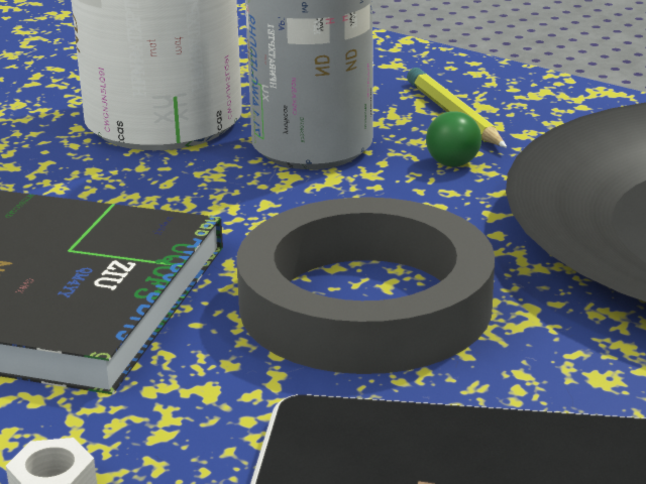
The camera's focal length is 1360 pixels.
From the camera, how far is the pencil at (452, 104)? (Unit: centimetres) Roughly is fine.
75
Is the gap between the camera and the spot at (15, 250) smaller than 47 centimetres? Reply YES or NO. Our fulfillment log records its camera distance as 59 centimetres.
NO
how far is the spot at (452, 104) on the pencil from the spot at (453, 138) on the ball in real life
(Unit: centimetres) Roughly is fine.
7
